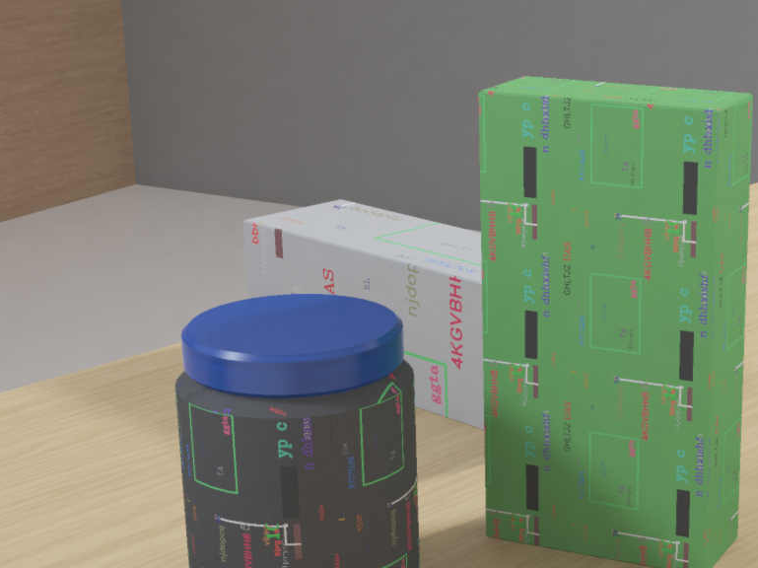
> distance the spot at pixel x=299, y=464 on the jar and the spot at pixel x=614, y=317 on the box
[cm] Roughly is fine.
13
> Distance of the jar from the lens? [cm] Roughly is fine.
56
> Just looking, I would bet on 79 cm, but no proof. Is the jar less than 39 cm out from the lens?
no
